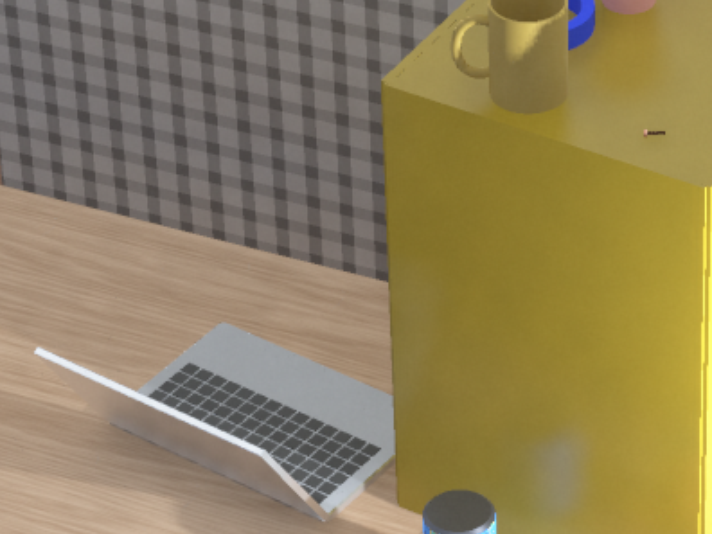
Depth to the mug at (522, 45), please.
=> ~386 cm
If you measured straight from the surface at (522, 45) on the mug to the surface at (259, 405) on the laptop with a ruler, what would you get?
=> ~71 cm
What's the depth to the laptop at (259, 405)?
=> ~441 cm
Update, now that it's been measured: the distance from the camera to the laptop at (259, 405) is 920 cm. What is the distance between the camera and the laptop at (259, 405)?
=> 920 cm
